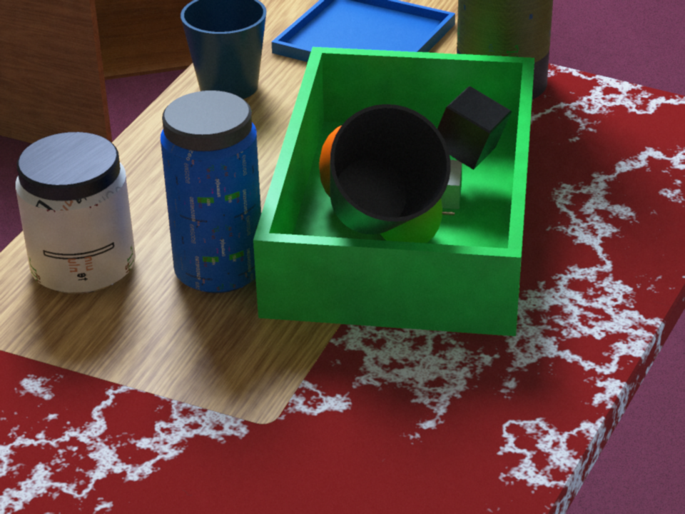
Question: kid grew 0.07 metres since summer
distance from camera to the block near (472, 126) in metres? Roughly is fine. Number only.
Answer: 1.28

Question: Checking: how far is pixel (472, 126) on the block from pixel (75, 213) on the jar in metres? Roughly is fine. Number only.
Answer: 0.34

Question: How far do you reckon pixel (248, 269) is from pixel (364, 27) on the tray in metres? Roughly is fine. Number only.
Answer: 0.44

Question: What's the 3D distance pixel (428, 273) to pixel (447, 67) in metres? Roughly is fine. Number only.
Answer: 0.29

